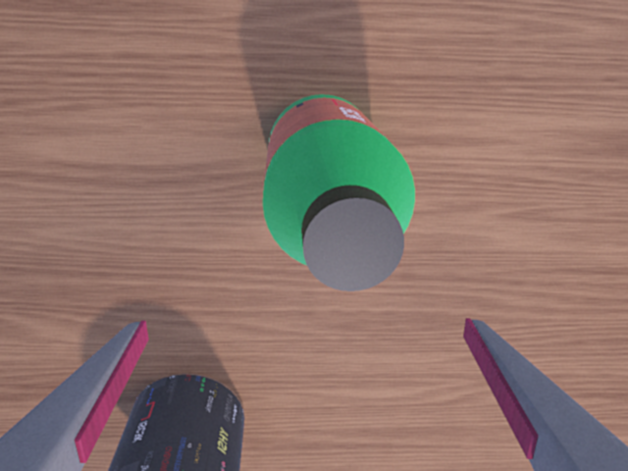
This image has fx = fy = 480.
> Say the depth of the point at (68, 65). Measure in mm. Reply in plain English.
The depth is 236 millimeters.
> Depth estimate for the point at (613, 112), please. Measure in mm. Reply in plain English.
I'd say 262 millimeters.
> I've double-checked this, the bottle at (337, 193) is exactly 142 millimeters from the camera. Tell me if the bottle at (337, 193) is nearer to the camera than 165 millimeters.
yes
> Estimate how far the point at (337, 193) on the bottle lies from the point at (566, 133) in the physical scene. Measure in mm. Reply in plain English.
185 millimeters
